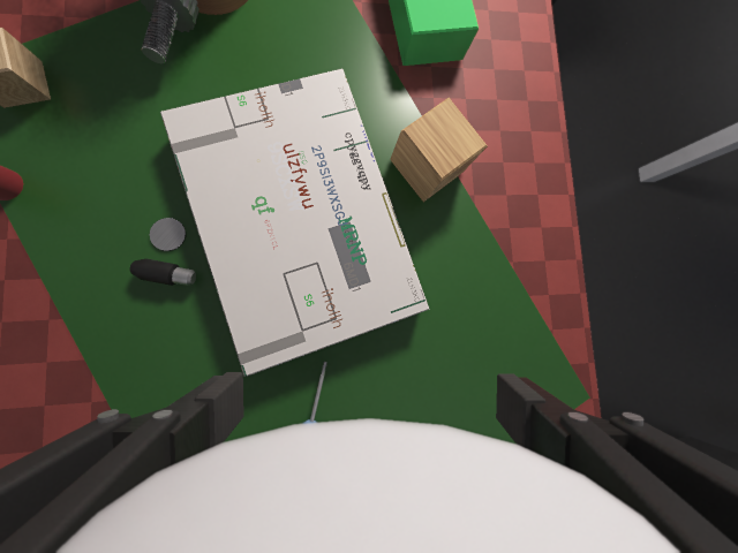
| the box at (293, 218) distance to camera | 9.1 inches |
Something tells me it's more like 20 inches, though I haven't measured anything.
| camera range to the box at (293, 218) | 9.1 inches |
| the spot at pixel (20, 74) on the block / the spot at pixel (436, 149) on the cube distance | 11.7 inches |
